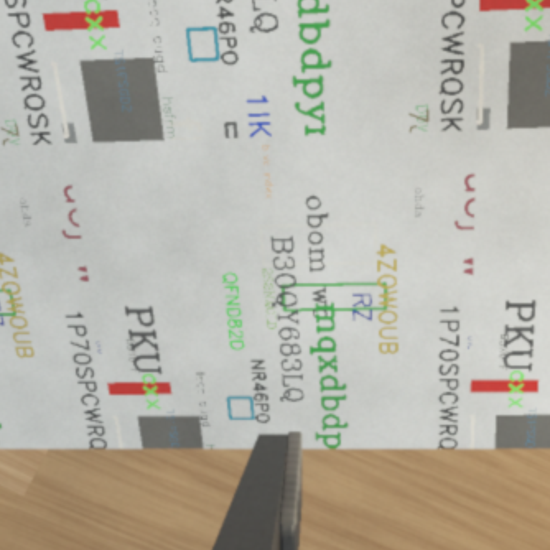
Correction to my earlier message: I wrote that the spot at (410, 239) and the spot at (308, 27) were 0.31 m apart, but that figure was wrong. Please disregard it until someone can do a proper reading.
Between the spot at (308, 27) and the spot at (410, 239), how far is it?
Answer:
Just about 0.074 m.
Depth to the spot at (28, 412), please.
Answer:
Roughly 0.29 m from the viewpoint.
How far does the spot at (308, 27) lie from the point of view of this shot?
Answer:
The camera is 0.219 m from the spot at (308, 27).
